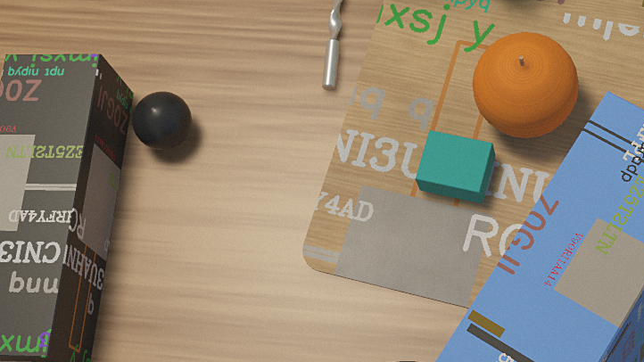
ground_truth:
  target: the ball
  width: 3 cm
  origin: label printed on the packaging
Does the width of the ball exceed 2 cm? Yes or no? yes
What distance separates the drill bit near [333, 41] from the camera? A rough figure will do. 71 cm
